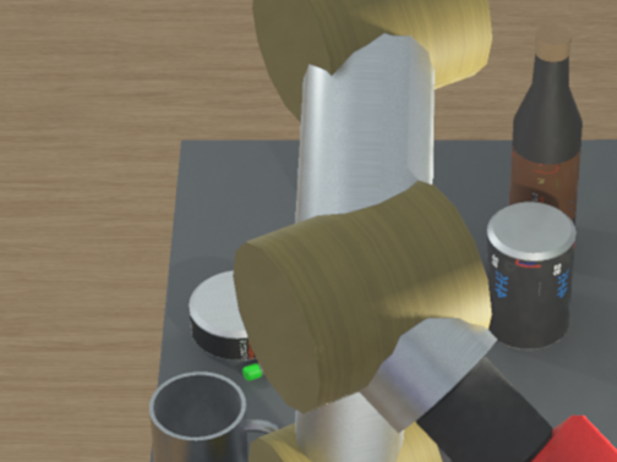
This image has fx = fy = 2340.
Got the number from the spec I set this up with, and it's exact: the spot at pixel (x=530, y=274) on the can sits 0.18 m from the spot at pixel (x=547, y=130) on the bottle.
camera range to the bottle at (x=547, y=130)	2.67 m.
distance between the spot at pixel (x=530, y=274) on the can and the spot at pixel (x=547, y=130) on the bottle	0.18 m.
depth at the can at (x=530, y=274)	2.6 m.
